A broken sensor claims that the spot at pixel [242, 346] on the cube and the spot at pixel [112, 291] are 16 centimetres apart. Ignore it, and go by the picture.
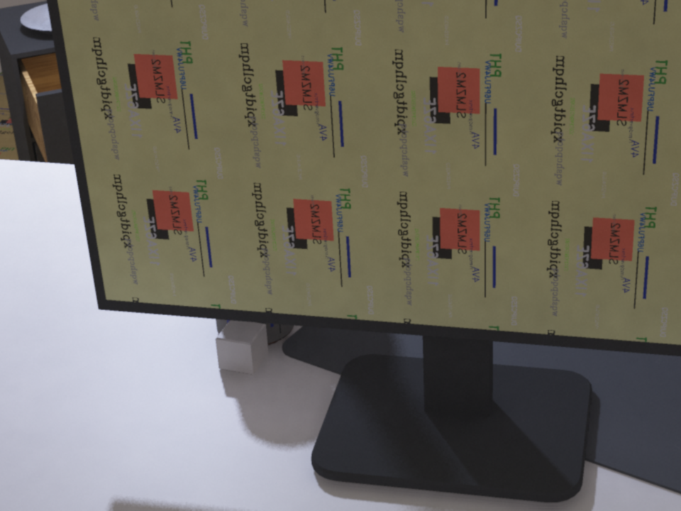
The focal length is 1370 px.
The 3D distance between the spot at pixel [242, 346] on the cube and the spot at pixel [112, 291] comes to 13.6 centimetres.
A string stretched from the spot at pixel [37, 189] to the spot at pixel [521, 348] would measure 63 centimetres.
